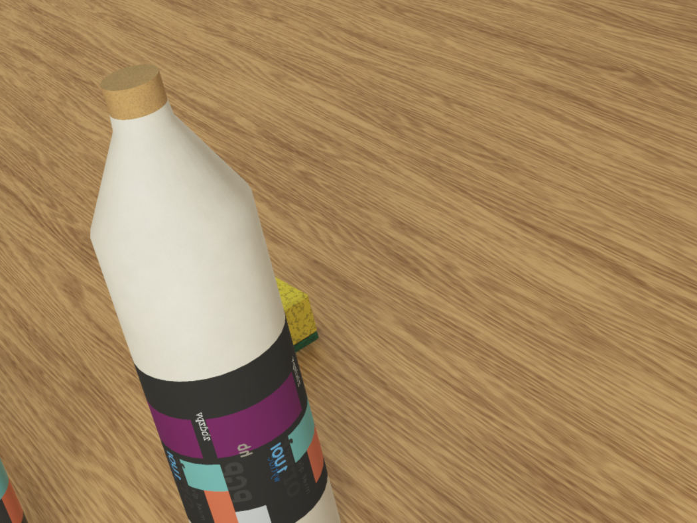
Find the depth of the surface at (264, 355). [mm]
Roughly 706 millimetres.

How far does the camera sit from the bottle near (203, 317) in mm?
Roughly 676 millimetres.

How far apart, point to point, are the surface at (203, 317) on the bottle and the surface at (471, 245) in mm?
Roughly 416 millimetres.

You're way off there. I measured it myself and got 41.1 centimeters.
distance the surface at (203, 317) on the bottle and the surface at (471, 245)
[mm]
411 millimetres.

